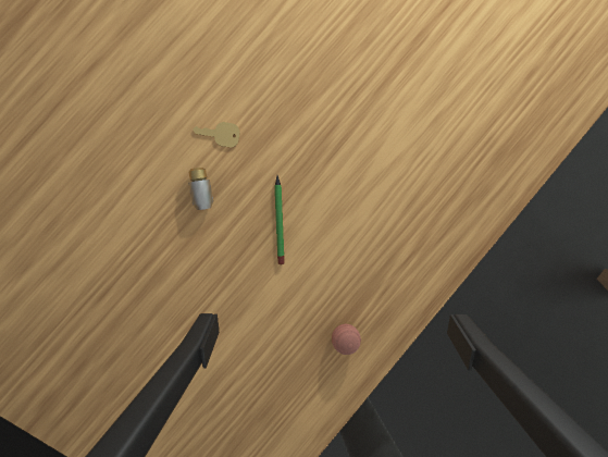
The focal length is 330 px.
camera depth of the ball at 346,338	38.7cm
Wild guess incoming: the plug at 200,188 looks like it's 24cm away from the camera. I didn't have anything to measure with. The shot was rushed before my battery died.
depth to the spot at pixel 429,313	43.8cm
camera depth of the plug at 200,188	34.9cm
